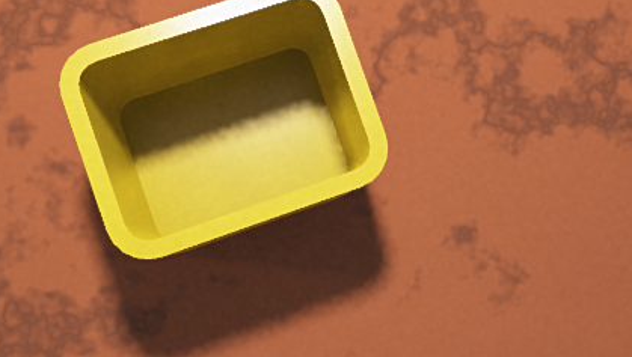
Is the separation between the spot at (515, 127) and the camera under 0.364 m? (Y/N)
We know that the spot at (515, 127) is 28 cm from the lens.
Y
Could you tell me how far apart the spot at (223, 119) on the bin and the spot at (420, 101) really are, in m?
It comes to 0.067 m.
